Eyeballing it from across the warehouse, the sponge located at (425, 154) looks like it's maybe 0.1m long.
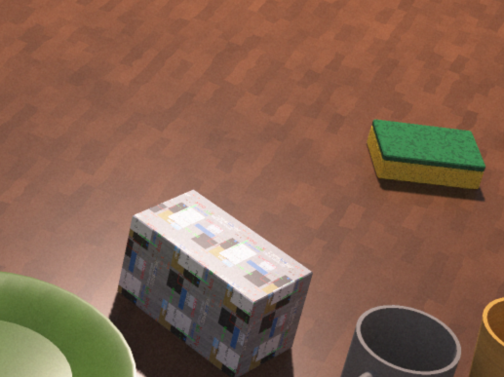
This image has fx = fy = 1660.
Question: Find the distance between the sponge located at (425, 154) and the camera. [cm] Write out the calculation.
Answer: True size ≈ 10.4 cm
Opposite edges: (369, 147), (484, 161)
Size in pixels = √((484 - 369)² + (161 - 147)²) = 116 px
Distance from the camera = focal length × true size / size in pixels = 1660 × 10.4 / 116 = 148.8 cm
